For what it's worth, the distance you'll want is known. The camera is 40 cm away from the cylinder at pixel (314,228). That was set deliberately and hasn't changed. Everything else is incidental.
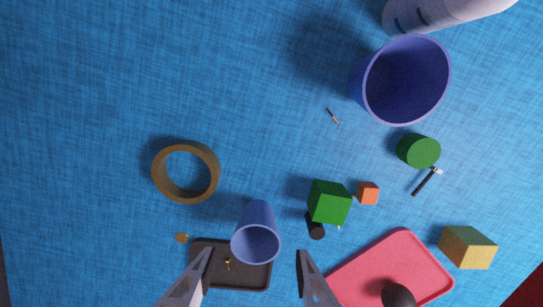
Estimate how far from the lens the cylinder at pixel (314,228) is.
40 cm
